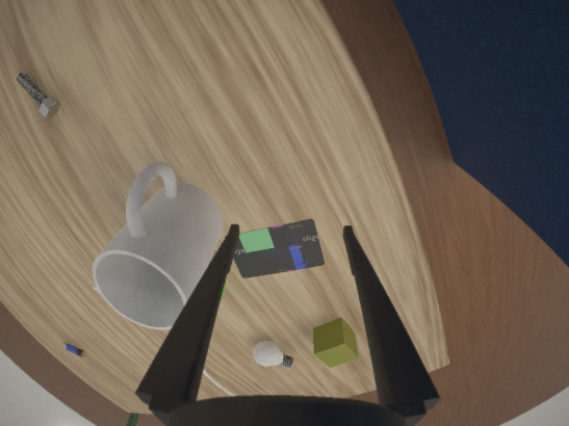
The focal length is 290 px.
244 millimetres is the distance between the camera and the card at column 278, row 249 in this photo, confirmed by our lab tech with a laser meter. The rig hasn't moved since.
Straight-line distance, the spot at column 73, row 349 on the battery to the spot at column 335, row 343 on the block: 440 millimetres.
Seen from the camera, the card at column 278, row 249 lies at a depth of 244 millimetres.
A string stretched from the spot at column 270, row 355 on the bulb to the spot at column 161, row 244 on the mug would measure 195 millimetres.
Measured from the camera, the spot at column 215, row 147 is 204 millimetres away.
